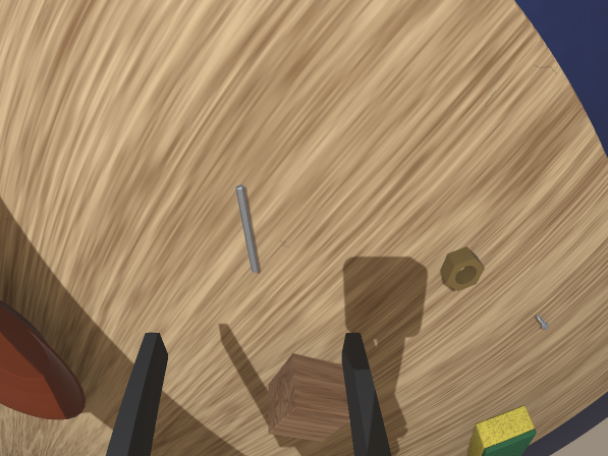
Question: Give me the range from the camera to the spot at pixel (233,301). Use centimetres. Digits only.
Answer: 18.4

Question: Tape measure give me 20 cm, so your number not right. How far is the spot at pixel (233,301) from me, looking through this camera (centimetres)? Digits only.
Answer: 20

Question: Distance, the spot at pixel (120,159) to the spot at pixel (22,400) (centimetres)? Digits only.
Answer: 27.3

